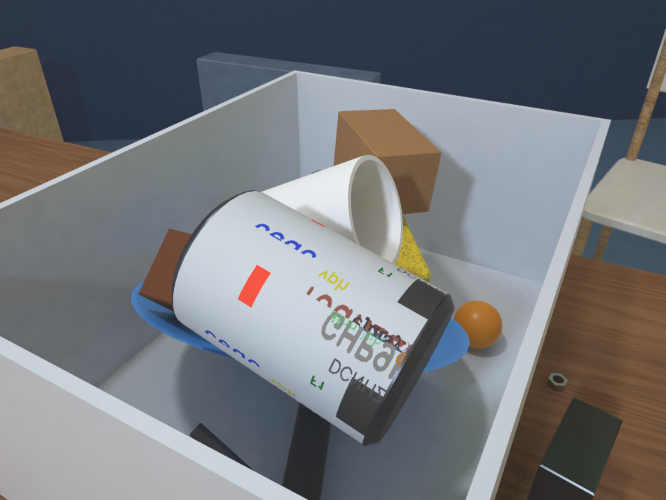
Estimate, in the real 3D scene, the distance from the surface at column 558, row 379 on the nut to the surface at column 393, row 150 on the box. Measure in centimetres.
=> 22.3
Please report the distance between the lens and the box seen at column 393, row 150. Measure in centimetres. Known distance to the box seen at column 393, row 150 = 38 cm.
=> 38
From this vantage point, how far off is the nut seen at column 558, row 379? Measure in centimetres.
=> 42.4
